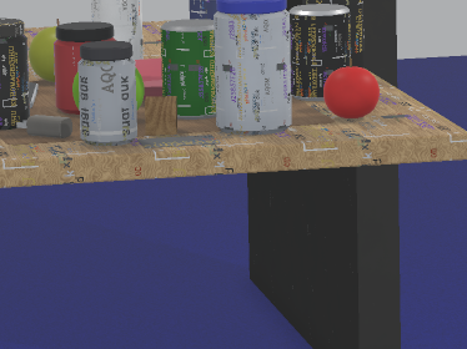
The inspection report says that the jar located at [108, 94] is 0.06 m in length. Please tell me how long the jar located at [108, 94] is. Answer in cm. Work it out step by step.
Real size ~ 6.0 cm (your figure)
So the length is 6.0 cm.
